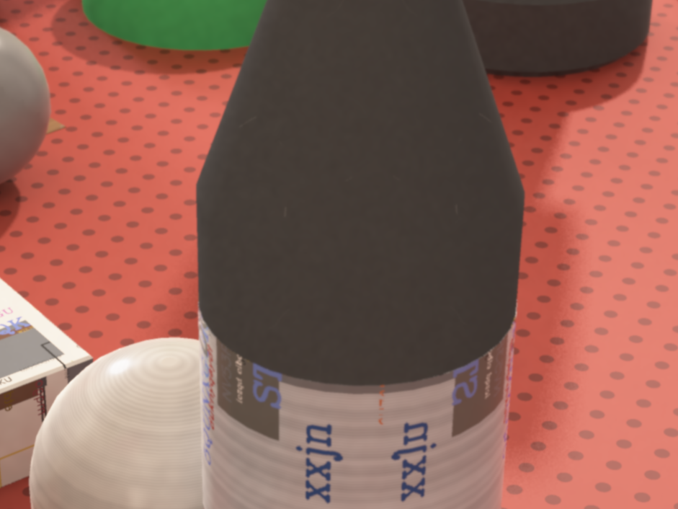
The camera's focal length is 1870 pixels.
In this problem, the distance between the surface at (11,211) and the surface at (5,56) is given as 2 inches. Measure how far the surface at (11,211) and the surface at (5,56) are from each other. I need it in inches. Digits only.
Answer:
2
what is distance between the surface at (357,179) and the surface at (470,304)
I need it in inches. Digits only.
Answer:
1.3
